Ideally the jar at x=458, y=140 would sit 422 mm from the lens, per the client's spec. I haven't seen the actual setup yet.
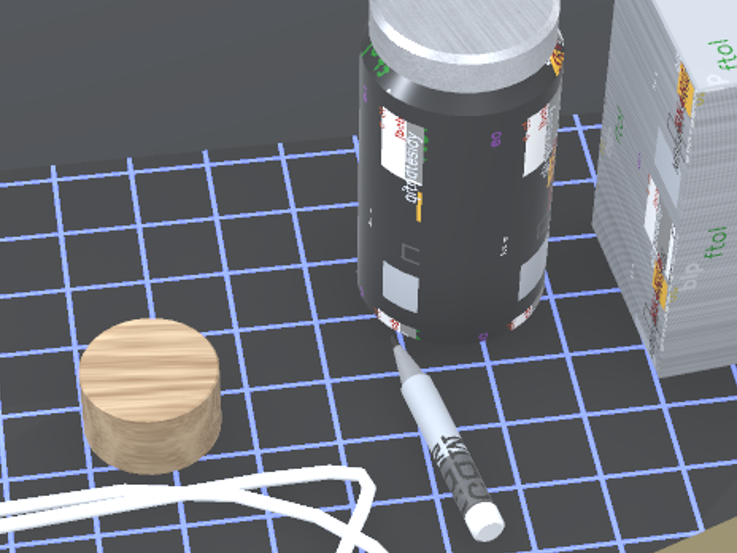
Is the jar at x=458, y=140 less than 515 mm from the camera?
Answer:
no
